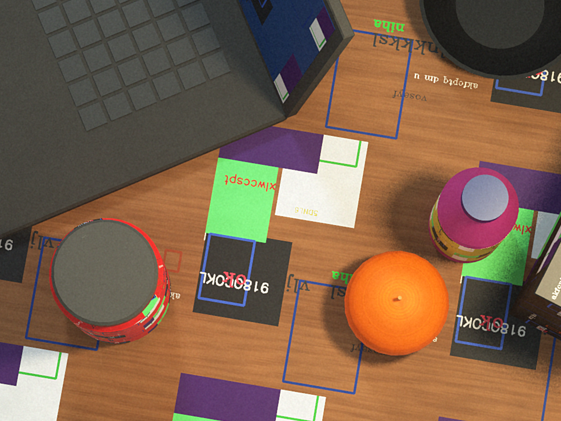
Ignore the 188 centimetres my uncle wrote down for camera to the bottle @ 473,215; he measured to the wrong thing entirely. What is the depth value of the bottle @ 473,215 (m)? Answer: 1.53 meters
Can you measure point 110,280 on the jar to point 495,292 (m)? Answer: 0.3 meters
